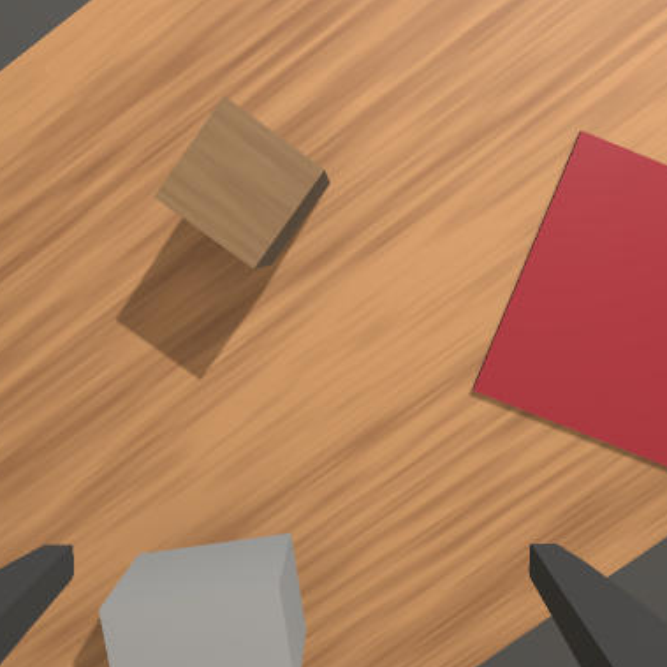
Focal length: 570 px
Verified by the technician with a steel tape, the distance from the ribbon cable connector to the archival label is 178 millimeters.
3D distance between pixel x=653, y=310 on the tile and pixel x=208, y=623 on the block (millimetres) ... 202
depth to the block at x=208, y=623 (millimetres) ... 208
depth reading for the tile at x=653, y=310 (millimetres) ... 219
